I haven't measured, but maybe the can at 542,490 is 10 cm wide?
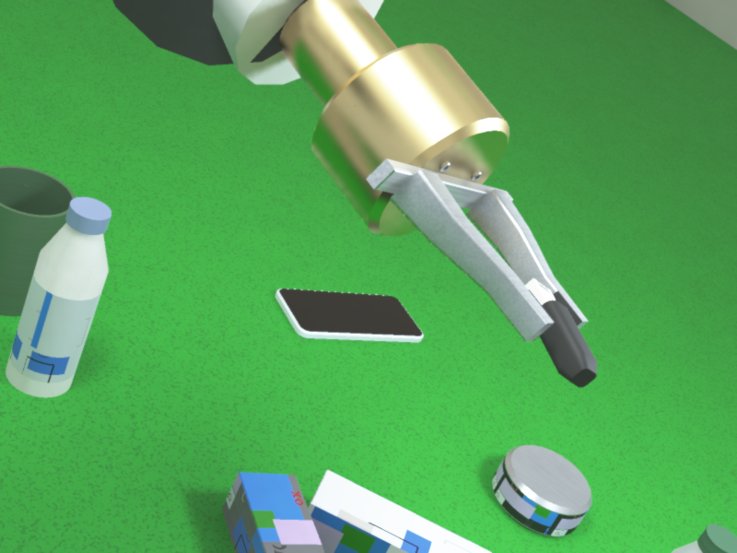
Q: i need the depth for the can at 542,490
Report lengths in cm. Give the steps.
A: True size ≈ 8.2 cm
Opposite edges: (501, 463), (582, 518)
Size in pixels = sqrt((582 - 501)^2 + (518 - 463)^2) = 98 px
Focal length ≈ 1080 px
Depth = focal length * true size / size in pixels = 1080 * 8.2 / 98 = 90.4 cm
